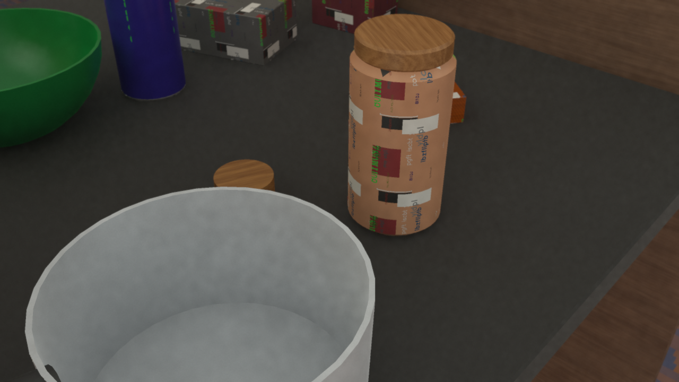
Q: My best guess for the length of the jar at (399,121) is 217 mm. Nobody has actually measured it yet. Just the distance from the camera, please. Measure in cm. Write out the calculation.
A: Real span ≈ 16.2 cm
Opposite edges: (400, 235), (403, 14)
Span in the image = √((403 − 400)² + (235 − 14)²) = 221 px
Focal length ≈ 690 px
Depth = focal length × real span ÷ span in the image = 690 × 16.2 ÷ 221 = 50.6 cm
